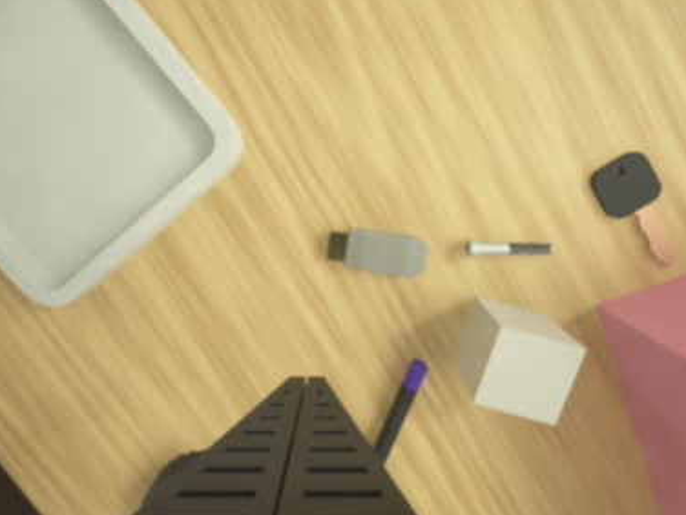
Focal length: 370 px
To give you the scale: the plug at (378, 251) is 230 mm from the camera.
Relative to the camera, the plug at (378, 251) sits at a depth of 230 mm.
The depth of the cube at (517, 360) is 205 mm.
